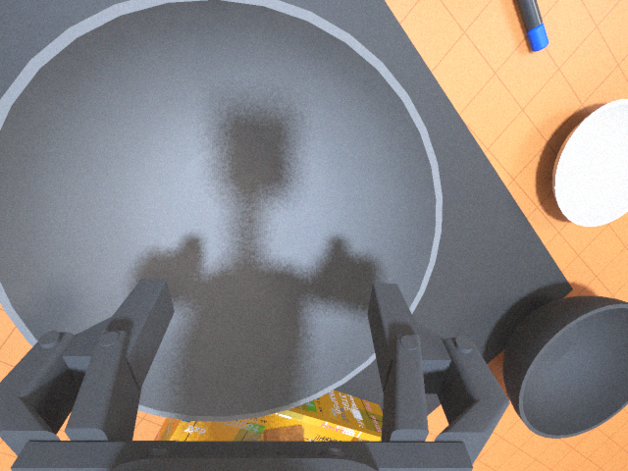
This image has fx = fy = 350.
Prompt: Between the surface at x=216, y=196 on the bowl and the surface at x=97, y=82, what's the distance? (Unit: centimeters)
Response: That's roughly 7.4 cm.

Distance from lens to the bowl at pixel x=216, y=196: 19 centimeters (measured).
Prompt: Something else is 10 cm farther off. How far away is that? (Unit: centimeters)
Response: It works out to 29 cm.

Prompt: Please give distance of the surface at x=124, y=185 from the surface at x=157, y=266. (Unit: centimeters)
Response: Straight line: 4.6 cm.

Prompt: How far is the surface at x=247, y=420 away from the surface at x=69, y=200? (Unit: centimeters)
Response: Straight line: 18.5 cm.

